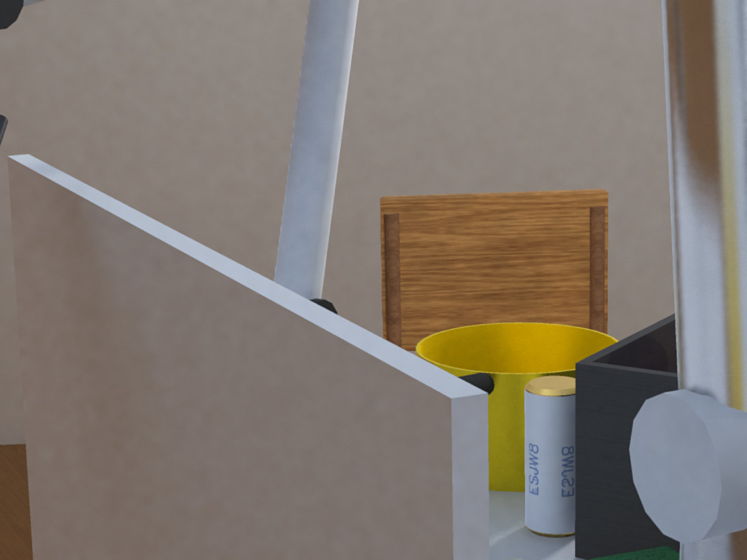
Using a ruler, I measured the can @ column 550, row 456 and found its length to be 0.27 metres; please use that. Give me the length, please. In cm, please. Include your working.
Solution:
True size ≈ 27.0 cm (your figure)
There's nothing to calculate: the length is 27.0 cm.
